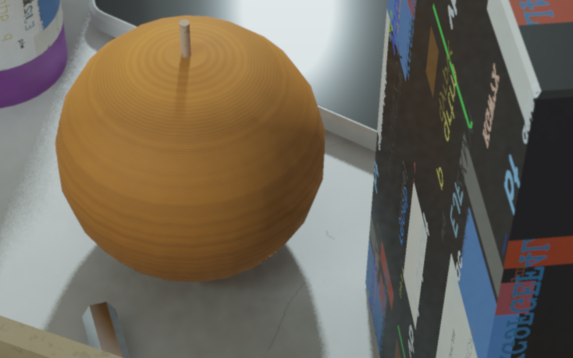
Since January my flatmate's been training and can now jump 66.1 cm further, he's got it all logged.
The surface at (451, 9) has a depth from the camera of 23.9 cm.
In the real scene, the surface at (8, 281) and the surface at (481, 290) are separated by 17.9 cm, point to point.
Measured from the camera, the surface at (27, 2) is 40.2 cm away.
